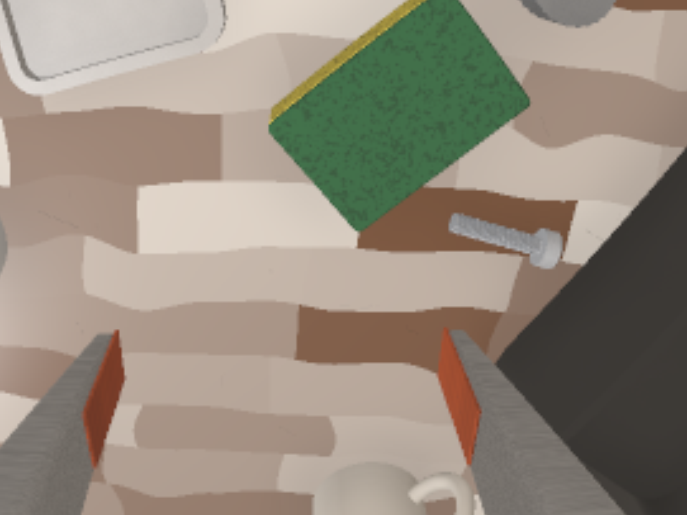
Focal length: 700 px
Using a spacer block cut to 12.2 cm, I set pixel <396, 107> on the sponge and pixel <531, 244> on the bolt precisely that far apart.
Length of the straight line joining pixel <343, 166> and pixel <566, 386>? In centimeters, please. 17 cm
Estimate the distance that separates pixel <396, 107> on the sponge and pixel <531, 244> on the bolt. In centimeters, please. 12.2 cm
